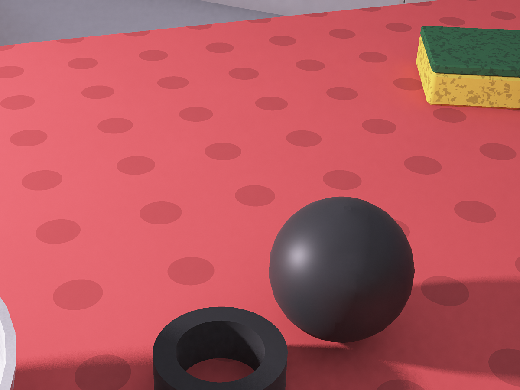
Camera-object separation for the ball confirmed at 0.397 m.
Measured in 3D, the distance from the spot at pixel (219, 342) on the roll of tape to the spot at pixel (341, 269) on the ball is 0.079 m.
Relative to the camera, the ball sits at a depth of 0.397 m.
